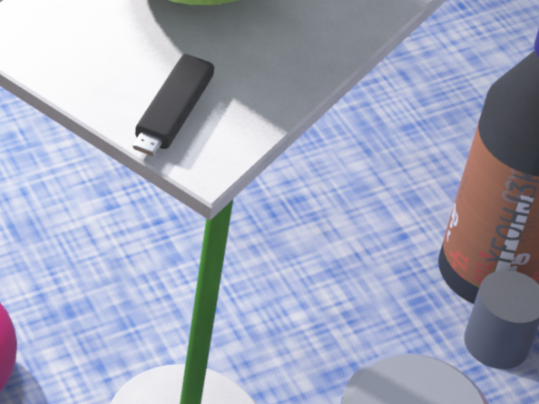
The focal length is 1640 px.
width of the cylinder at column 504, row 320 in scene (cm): 3.3
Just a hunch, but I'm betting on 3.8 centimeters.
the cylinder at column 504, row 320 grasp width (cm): 3.3
